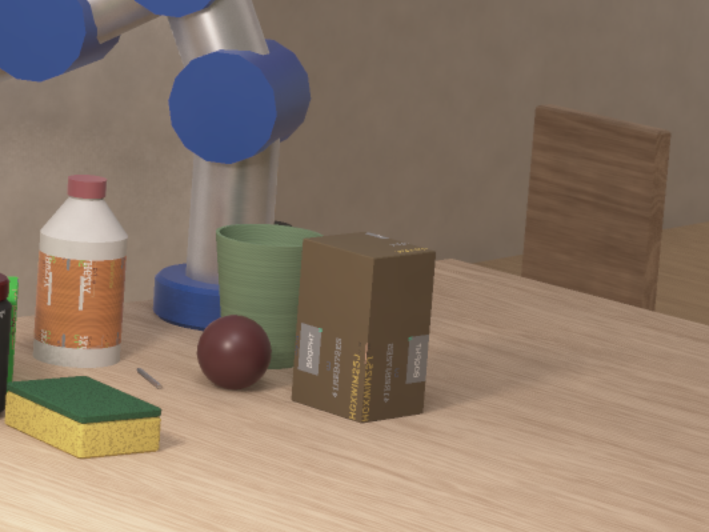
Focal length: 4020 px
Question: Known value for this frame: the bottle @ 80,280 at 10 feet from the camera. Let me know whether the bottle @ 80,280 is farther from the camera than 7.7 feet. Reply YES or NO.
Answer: YES

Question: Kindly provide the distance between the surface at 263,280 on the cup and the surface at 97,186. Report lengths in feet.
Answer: 0.5 feet

